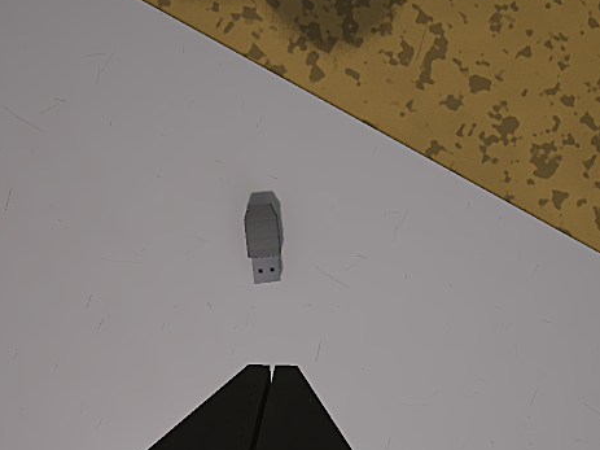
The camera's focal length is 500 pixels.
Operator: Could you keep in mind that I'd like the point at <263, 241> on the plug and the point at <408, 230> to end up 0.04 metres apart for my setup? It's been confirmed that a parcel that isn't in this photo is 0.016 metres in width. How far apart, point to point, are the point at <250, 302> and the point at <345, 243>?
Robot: 0.052 metres
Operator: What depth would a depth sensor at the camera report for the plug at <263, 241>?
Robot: 0.226 metres
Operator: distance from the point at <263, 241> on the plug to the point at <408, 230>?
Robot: 0.07 metres
